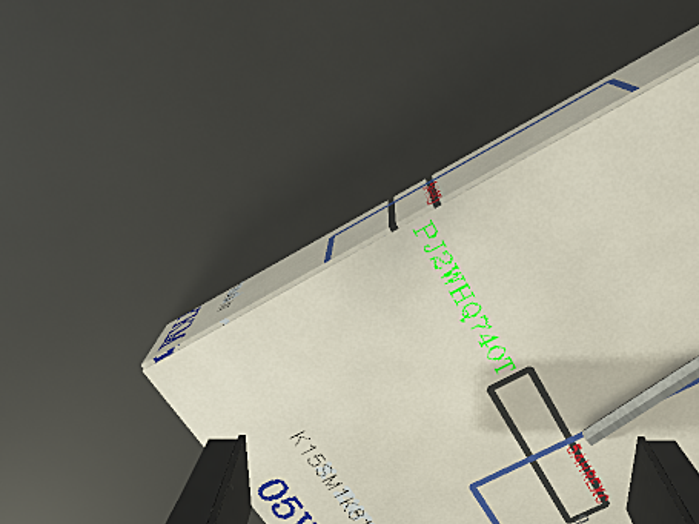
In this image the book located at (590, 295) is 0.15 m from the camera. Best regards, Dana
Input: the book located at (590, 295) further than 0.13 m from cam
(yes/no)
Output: Yes
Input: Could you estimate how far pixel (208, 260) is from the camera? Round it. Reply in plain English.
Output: 0.17 m.
